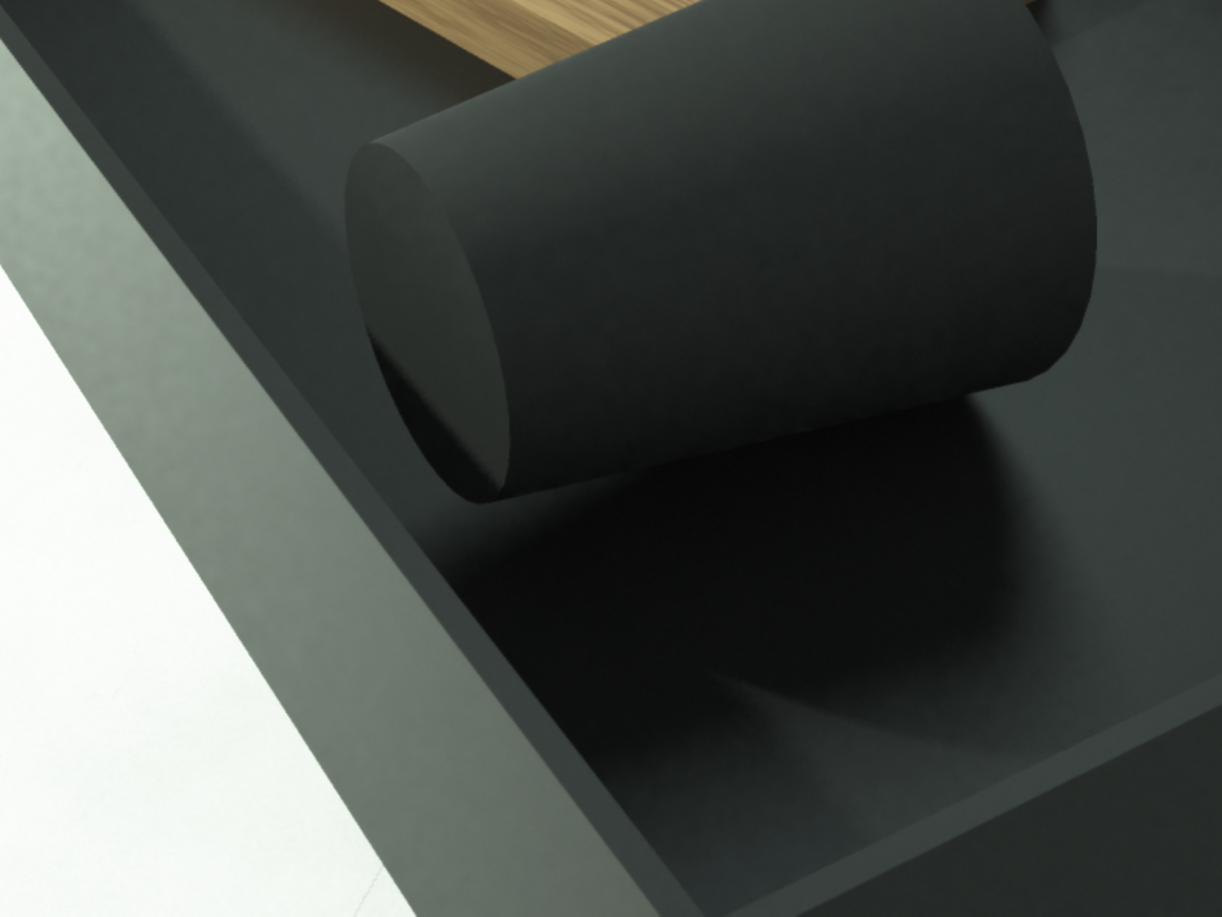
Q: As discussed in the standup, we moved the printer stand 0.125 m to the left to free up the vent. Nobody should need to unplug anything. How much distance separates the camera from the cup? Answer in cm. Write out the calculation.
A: Real span ≈ 7.6 cm
Edge pixels: (674, 13), (771, 439)
Apparent span = sqrt((771 - 674)^2 + (439 - 13)^2) = 437 px
Focal length ≈ 2230 px
Distance = focal length * real span / apparent span = 2230 * 7.6 / 437 = 38.8 cm
